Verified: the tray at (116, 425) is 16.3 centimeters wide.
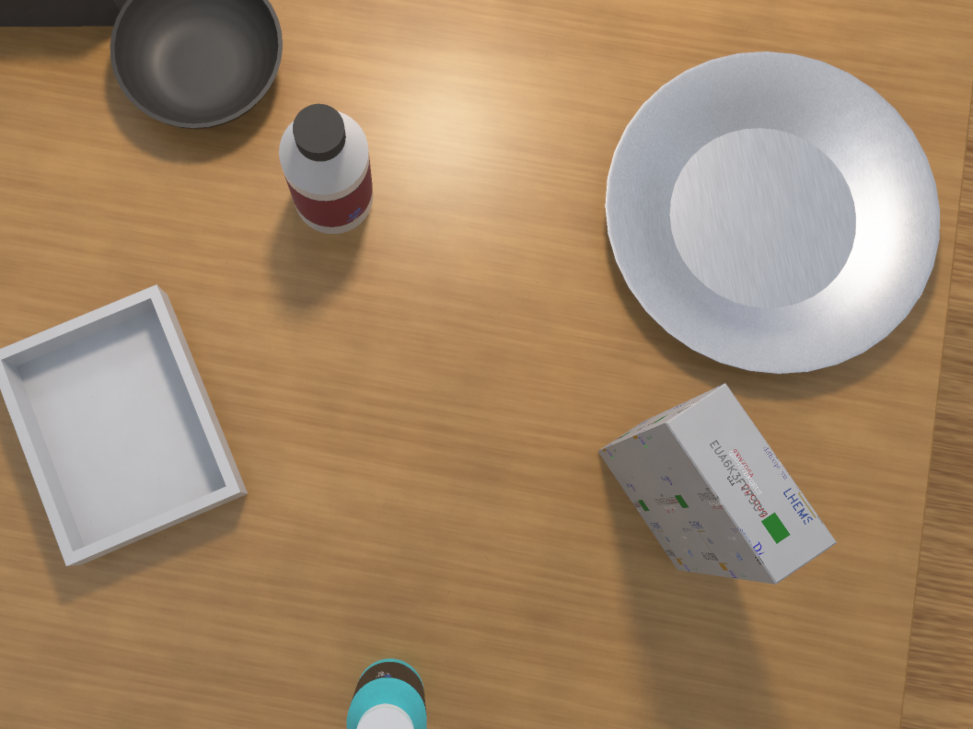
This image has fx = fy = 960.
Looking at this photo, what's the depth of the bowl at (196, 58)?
Approximately 91 centimeters.
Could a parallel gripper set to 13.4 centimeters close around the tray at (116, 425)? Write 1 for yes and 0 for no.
0
